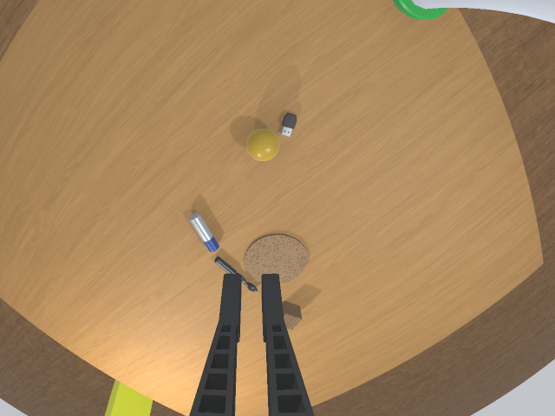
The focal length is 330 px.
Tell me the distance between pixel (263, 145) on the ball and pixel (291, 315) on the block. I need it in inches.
12.4 in
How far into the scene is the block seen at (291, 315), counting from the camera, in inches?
22 in
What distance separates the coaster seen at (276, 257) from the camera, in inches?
20.9 in
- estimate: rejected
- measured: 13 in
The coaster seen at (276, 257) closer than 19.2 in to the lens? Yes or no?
yes
